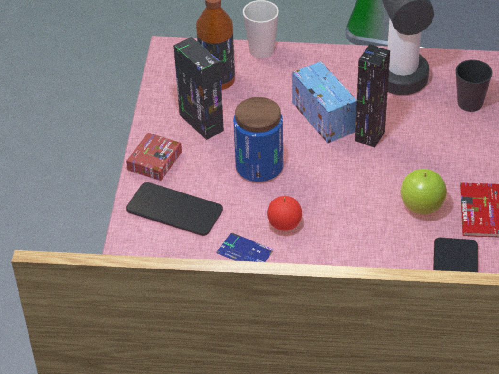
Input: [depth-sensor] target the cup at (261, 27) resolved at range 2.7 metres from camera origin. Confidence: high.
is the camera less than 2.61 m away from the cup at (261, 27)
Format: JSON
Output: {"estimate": false}
